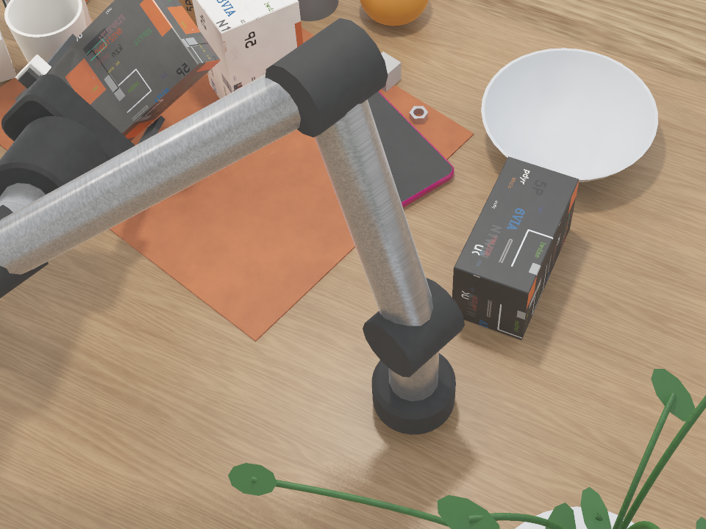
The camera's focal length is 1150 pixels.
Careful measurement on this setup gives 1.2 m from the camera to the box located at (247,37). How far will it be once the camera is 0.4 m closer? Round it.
0.8 m
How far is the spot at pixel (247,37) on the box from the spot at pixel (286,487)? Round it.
0.59 m
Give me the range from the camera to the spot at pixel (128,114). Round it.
1.16 m
